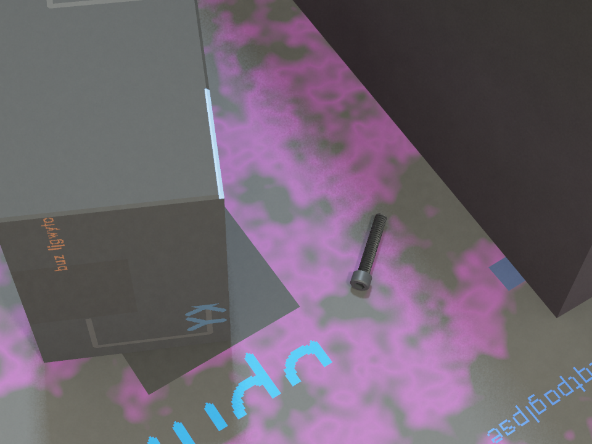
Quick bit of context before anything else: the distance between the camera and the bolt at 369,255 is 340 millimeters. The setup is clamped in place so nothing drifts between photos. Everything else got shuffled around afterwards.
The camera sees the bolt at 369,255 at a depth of 340 millimeters.
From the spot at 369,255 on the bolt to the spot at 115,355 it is 80 millimeters.
